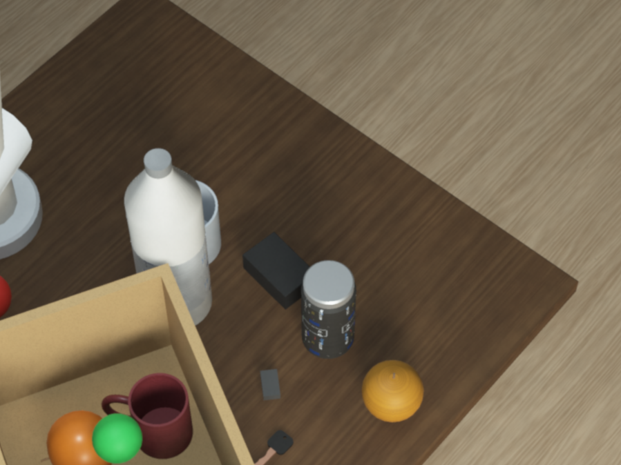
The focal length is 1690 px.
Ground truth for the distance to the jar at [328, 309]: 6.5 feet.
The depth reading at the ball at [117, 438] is 6.2 feet.
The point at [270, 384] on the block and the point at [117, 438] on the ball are 0.8 feet apart.
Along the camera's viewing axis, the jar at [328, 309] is 6.5 feet out.
